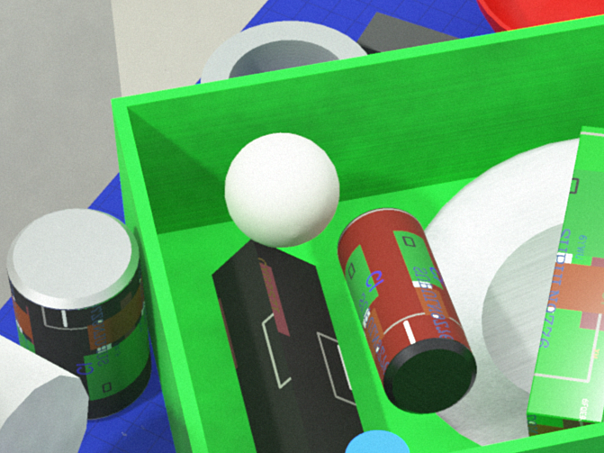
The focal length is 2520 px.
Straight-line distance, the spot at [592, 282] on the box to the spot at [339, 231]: 0.21m.
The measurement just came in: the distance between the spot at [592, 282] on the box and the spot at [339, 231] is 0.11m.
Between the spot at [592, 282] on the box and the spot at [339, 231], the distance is 0.11m.
